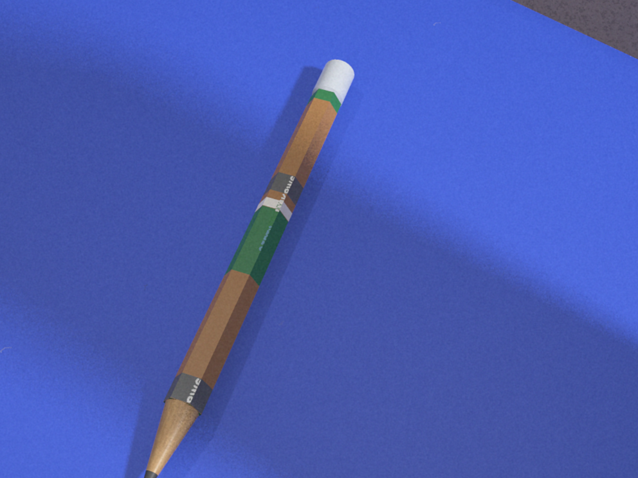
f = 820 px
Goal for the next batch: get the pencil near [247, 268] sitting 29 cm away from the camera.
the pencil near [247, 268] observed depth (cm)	20.7
